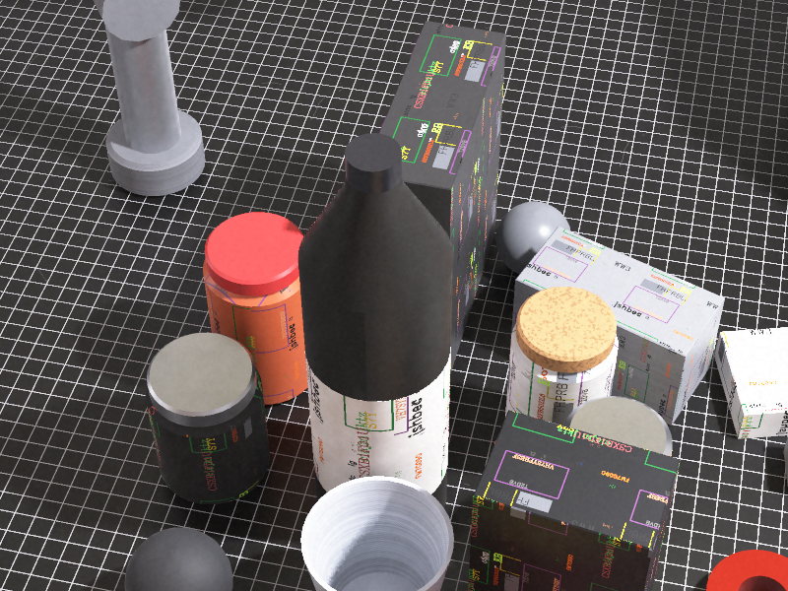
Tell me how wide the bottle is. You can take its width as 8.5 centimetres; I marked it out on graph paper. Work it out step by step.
Actual span = 8.5 cm (your figure)
Answer: 8.5 cm
